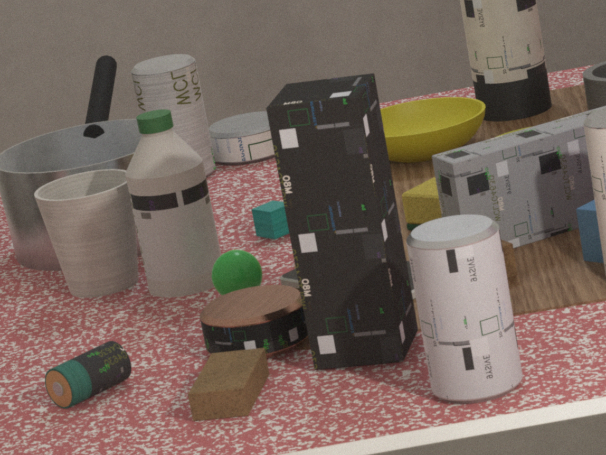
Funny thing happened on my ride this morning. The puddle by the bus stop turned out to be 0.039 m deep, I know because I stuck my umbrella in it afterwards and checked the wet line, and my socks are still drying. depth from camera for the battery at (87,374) About 1.81 m
